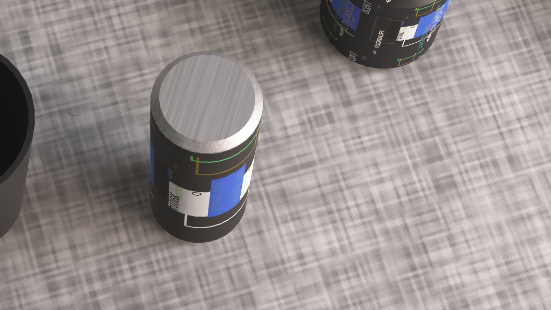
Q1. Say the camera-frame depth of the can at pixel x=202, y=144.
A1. ~68 cm.

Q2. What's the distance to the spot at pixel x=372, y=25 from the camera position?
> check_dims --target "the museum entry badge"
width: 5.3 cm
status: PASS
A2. ~80.2 cm.

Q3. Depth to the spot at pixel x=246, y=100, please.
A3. ~68.9 cm.

